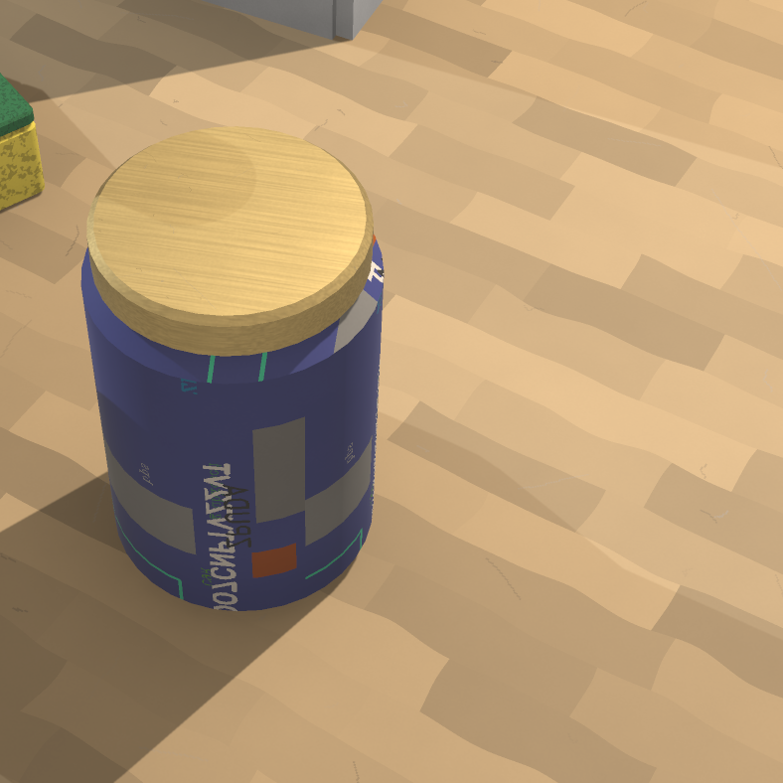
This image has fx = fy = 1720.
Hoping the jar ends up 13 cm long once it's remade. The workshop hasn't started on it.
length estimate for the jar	14.6 cm.
